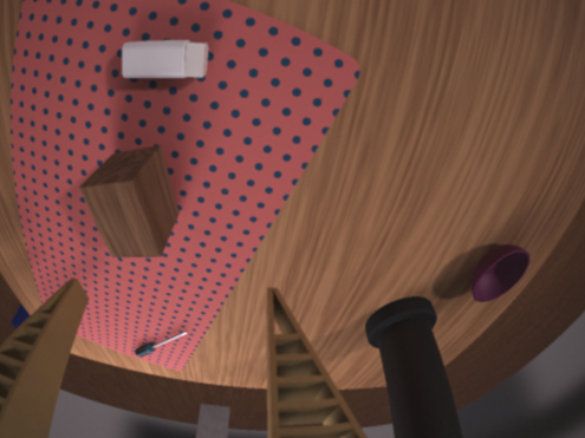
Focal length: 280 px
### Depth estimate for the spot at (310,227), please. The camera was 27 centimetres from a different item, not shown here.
Roughly 22.6 centimetres.

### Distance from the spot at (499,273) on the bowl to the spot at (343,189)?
Roughly 23.7 centimetres.

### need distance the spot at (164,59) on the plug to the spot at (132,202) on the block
Roughly 8.4 centimetres.

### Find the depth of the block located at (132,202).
Roughly 14.2 centimetres.

